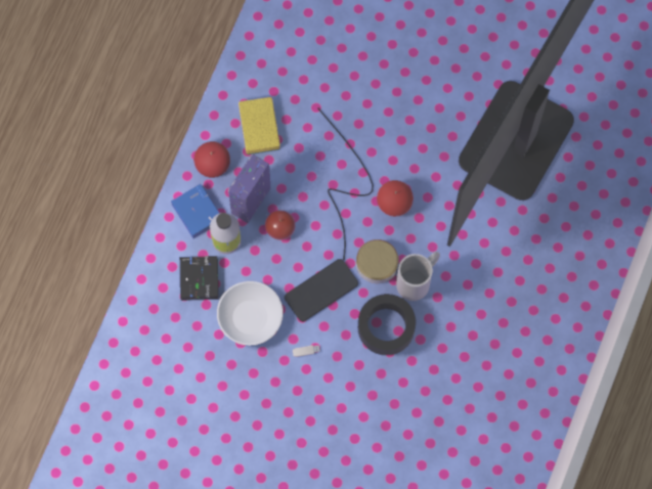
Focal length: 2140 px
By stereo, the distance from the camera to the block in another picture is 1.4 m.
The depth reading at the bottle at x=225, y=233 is 4.19 m.
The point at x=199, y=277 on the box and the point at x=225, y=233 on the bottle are 0.12 m apart.
